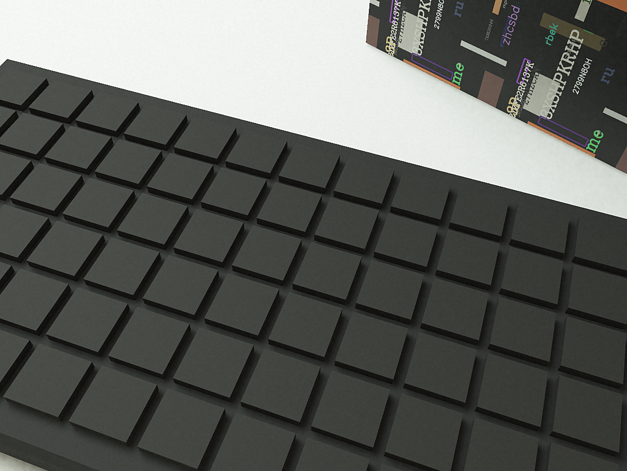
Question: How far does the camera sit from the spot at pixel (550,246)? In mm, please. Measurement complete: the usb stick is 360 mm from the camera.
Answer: 197 mm

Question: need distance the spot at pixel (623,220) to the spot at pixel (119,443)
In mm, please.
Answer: 164 mm

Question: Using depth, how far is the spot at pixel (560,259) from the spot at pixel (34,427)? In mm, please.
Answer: 155 mm

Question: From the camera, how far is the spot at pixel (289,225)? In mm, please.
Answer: 200 mm

